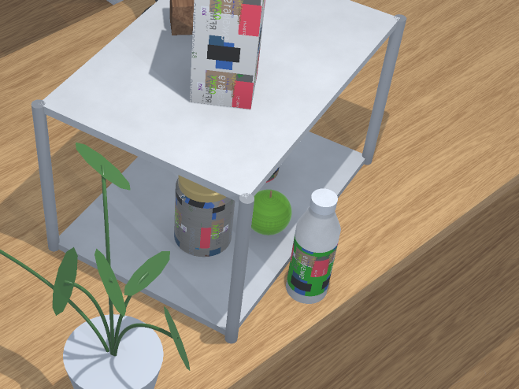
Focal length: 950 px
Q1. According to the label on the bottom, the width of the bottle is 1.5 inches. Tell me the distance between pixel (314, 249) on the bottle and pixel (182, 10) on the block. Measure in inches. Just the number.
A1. 9.6

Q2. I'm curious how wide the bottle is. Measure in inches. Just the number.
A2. 1.5

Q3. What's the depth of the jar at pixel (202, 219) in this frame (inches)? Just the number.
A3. 34.5

